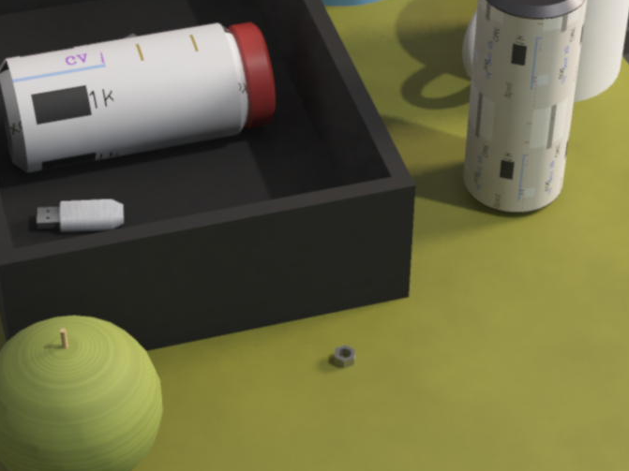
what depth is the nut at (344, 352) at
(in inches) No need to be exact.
35
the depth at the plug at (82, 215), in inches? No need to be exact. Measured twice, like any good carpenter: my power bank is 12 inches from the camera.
37
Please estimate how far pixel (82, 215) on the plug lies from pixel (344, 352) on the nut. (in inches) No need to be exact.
6
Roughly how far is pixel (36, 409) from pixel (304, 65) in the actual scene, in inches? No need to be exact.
12
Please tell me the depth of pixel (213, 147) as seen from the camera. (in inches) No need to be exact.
40
